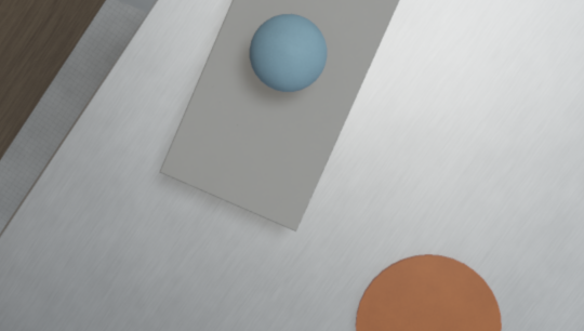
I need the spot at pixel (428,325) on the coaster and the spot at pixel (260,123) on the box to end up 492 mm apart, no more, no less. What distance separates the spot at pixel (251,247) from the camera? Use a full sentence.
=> The camera sees the spot at pixel (251,247) at a depth of 433 mm.
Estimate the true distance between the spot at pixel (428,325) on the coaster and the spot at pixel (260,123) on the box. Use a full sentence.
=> The direct distance between the spot at pixel (428,325) on the coaster and the spot at pixel (260,123) on the box works out to 174 mm.
